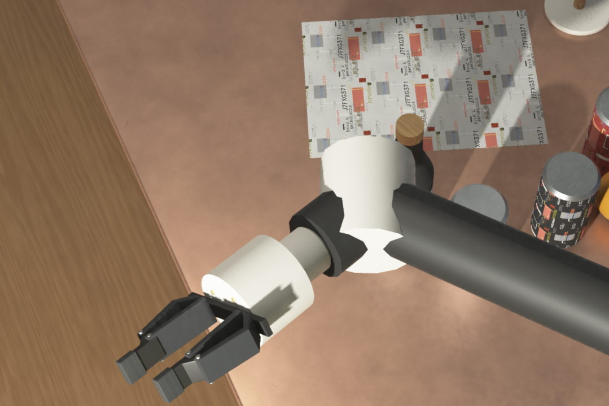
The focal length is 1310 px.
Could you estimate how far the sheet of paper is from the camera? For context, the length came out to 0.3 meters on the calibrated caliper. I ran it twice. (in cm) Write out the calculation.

Real span ≈ 30.0 cm (as stated)
Edges: (306, 90), (536, 76)
Span in the image = √((536 − 306)² + (90 − 76)²) = 230 px
Depth = focal length × real span / span in the image = 1310 × 30.0 / 230 = 170.9 cm
